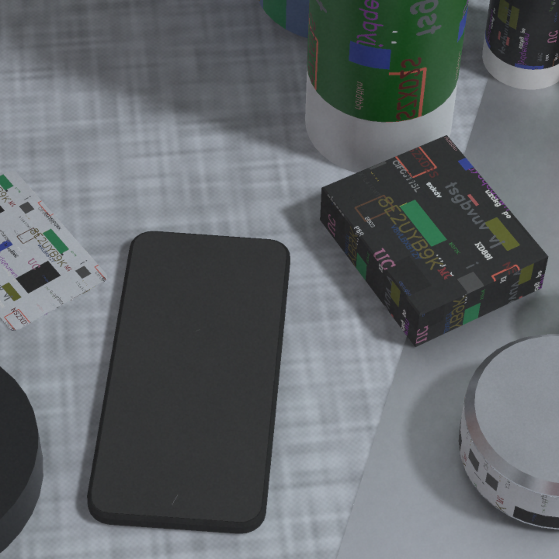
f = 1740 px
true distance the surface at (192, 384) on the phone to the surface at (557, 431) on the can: 166 mm.
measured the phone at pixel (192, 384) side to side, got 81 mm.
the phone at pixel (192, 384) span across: 81 mm.
